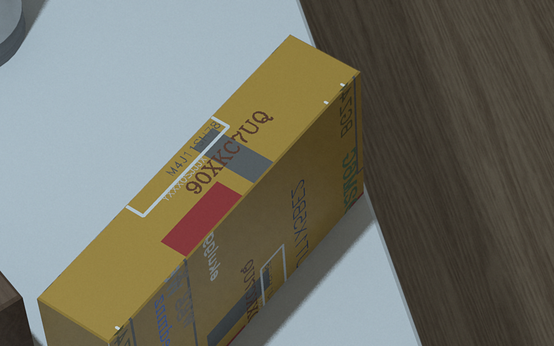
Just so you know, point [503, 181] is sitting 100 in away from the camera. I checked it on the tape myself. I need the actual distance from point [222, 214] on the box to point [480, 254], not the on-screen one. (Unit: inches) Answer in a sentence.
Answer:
From point [222, 214] on the box to point [480, 254] it is 51.2 in.
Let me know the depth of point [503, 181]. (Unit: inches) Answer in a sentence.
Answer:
Point [503, 181] has a depth from the camera of 100 in.
